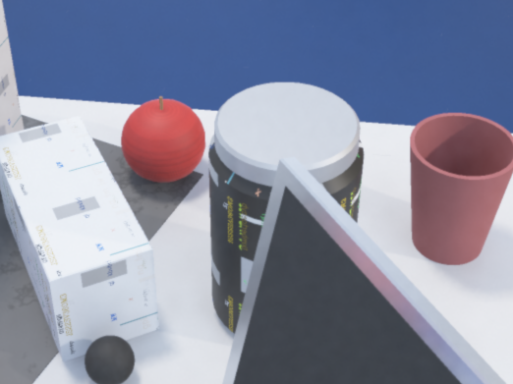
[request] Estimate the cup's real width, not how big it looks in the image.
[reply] roughly 5.7 centimetres
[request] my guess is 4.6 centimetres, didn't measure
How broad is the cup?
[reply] About 5.7 centimetres across.
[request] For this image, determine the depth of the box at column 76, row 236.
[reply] The camera is 55.2 centimetres from the box at column 76, row 236.
